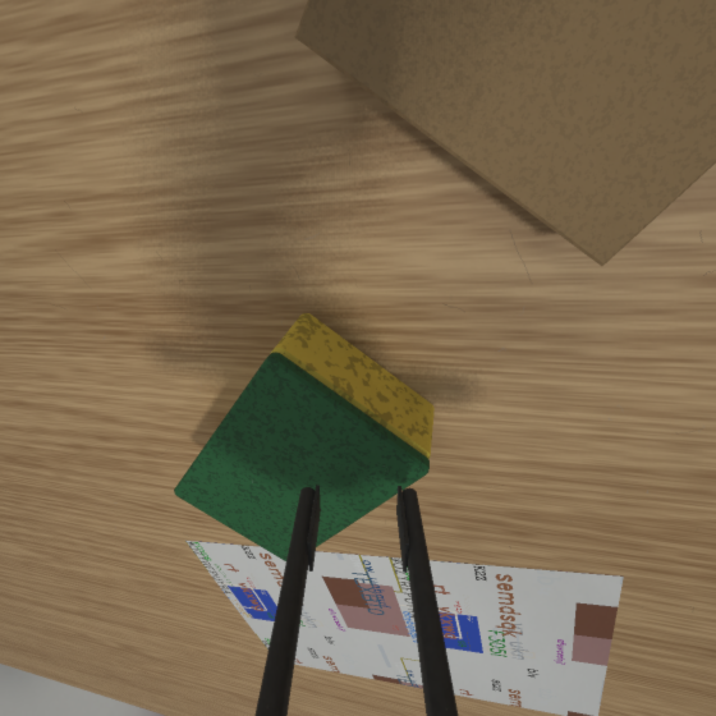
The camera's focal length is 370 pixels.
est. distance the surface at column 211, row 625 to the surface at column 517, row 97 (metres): 0.49
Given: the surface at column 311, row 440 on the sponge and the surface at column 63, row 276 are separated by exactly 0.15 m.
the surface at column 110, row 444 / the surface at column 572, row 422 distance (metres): 0.28
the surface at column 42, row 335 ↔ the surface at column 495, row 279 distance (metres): 0.24
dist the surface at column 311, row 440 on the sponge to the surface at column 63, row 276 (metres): 0.15
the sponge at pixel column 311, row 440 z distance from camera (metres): 0.15
